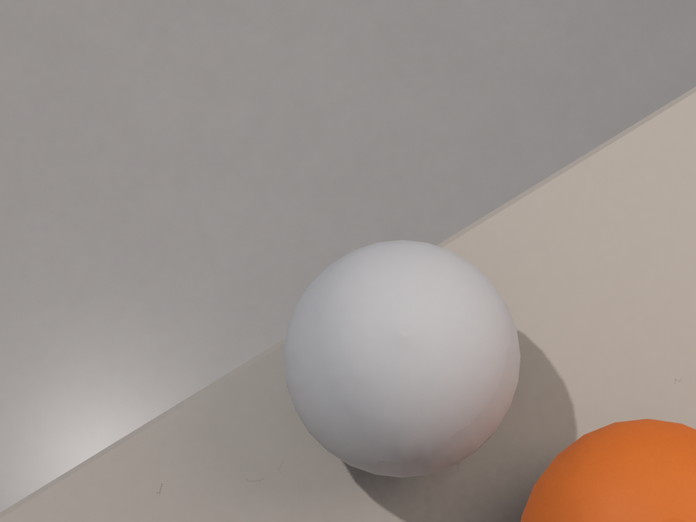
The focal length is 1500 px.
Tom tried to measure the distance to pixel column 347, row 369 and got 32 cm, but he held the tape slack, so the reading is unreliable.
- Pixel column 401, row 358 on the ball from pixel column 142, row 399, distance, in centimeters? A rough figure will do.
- My estimate is 86 cm.
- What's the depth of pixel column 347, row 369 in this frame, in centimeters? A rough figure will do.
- Somewhere near 40 cm.
